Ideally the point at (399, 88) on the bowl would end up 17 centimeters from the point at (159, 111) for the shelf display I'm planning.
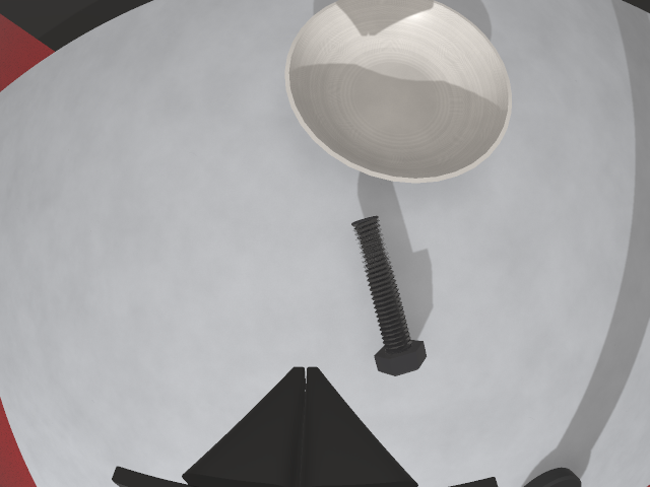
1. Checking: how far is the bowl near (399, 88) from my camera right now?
23 centimeters
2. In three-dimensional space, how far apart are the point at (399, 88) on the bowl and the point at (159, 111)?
21 centimeters
